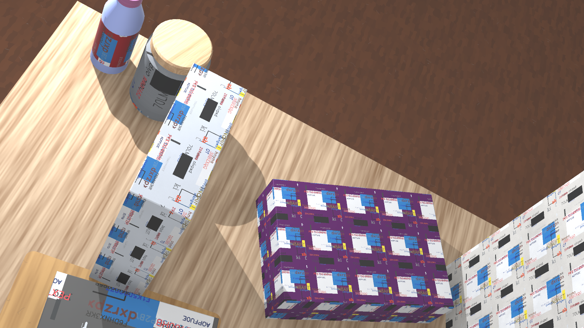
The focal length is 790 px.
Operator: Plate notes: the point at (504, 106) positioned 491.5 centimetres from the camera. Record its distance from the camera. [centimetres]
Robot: 491.5 centimetres
